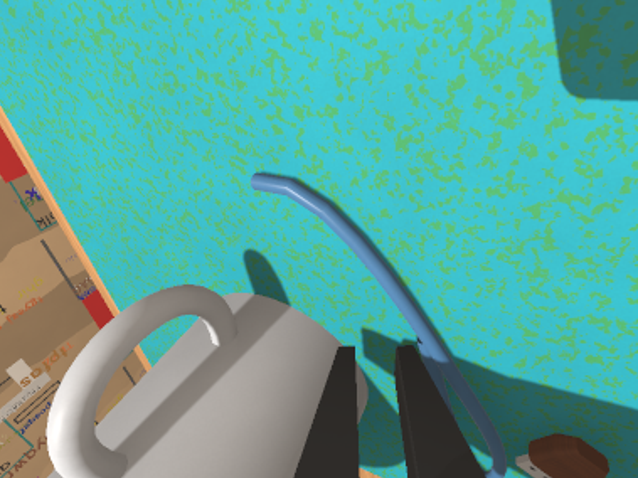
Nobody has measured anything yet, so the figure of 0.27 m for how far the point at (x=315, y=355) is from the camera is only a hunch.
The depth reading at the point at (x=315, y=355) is 0.15 m.
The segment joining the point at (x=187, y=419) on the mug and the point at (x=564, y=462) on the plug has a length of 0.12 m.
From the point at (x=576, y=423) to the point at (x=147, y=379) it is 0.15 m.
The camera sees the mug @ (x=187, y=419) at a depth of 0.12 m.
